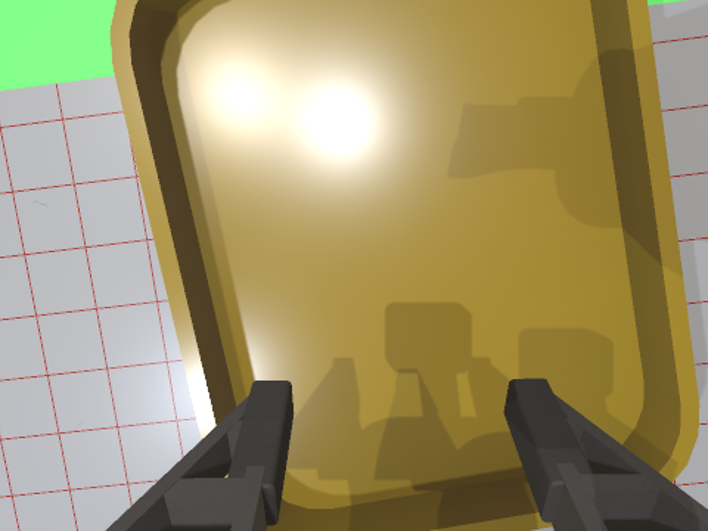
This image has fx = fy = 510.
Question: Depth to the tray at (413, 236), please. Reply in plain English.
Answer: Relative to the camera, the tray at (413, 236) sits at a depth of 0.234 m.

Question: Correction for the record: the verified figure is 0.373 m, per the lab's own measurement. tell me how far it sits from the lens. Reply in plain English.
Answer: Relative to the camera, the tray at (413, 236) sits at a depth of 0.373 m.

